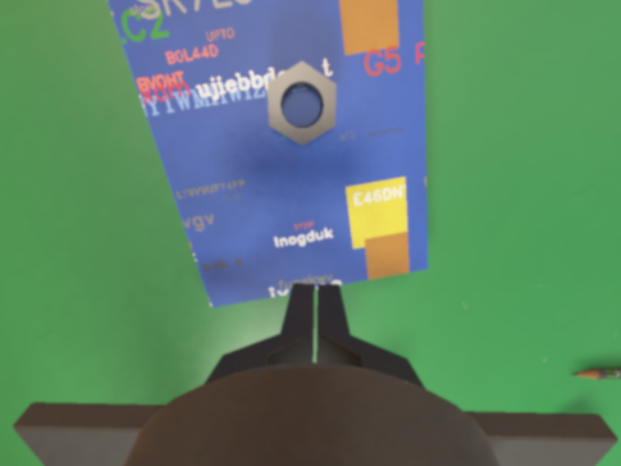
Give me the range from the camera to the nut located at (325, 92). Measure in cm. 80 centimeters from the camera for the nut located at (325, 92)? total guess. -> About 15 cm
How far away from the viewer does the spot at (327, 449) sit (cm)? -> About 3.8 cm
